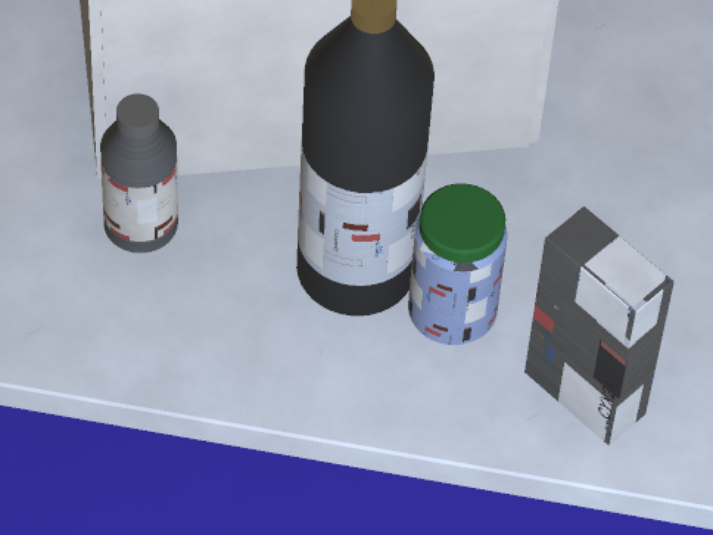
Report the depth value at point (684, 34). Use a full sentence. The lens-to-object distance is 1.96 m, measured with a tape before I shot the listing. The range from the camera to point (684, 34) is 1.96 m.
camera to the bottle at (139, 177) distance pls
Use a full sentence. The bottle at (139, 177) is at a depth of 1.79 m.
